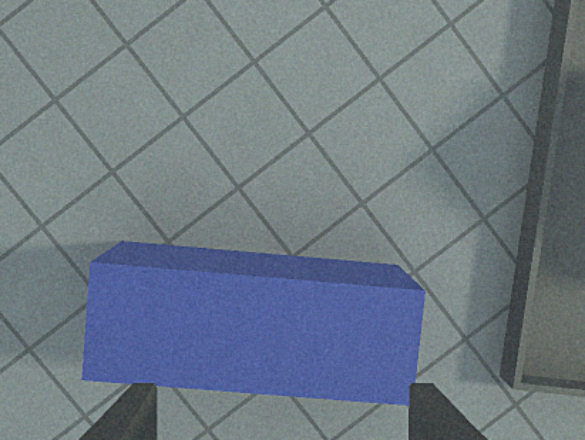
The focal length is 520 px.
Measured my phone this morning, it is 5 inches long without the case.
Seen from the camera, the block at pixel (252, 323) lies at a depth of 6 inches.
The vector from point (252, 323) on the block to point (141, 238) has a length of 2 inches.
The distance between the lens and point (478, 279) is 8 inches.
